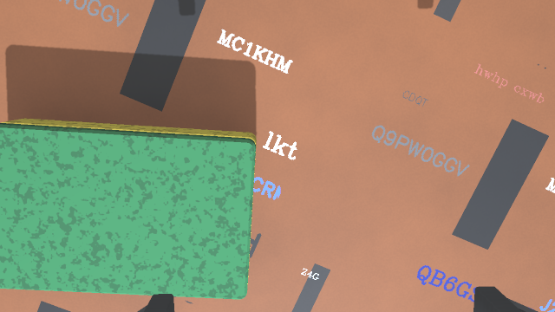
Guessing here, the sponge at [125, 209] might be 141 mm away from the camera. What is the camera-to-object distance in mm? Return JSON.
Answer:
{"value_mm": 165}
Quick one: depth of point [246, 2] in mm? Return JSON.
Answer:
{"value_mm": 178}
